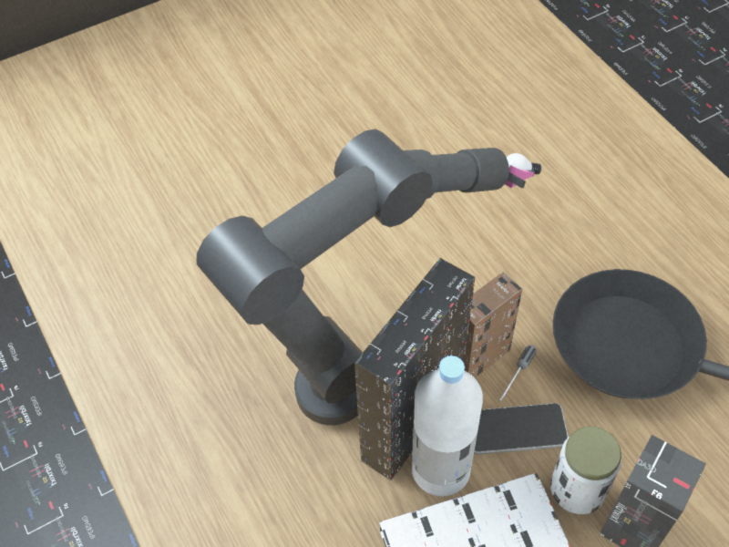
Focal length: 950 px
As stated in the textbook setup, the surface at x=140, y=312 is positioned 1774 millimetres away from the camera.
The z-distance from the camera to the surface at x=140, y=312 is 1774 millimetres.
